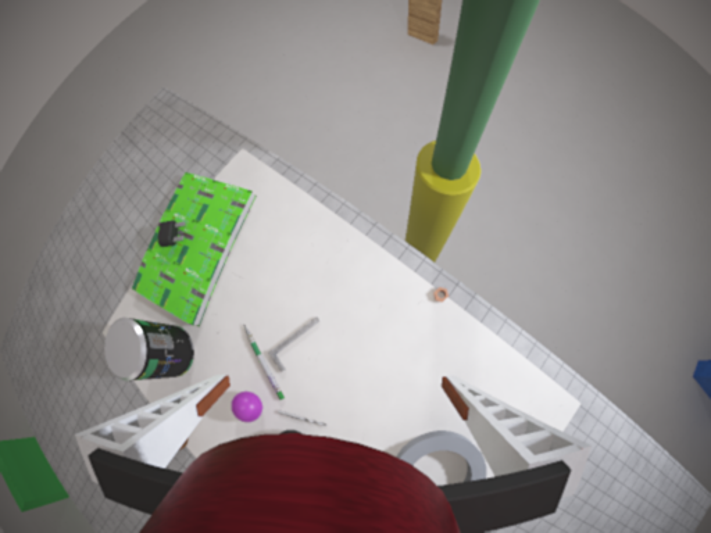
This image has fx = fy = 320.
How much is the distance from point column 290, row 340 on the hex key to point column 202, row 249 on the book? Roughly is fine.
~18 centimetres
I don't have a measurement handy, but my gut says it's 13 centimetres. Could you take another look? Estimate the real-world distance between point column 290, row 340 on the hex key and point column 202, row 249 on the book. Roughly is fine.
~18 centimetres
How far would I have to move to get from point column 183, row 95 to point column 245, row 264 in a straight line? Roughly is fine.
~205 centimetres
